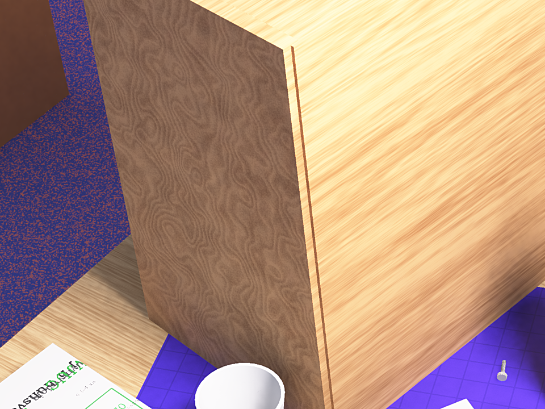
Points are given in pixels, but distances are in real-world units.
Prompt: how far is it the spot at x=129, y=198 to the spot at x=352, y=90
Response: around 0.35 metres

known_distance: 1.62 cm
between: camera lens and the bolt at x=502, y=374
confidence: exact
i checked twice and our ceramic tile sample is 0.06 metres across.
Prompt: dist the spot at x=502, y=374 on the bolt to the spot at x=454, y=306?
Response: around 0.08 metres

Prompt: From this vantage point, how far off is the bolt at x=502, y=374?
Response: That 1.62 cm doesn't fit this picture. I'd estimate 1.62 metres.

